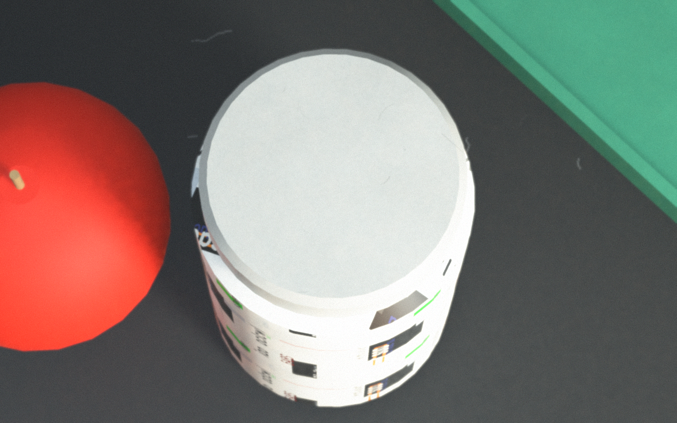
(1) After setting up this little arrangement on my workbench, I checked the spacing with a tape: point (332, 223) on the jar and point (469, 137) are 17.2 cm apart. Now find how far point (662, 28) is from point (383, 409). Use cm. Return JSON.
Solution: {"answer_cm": 16.1}
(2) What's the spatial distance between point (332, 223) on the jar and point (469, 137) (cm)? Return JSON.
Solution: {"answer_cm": 17.2}
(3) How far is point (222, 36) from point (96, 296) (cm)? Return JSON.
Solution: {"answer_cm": 12.3}
